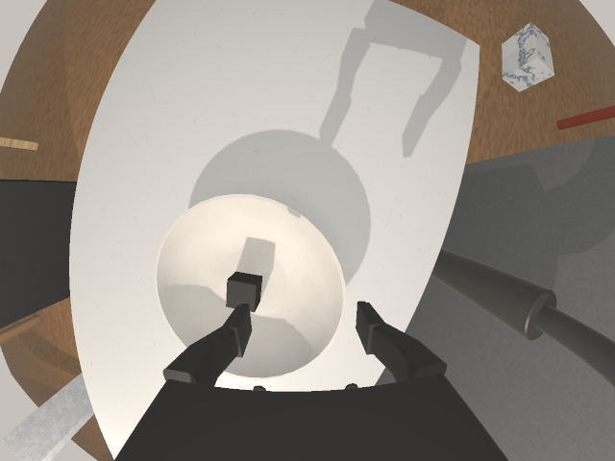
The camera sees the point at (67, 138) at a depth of 38 inches.
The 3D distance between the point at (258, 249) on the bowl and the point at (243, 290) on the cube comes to 2 inches.
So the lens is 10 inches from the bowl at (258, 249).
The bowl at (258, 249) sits 10 inches from the camera.
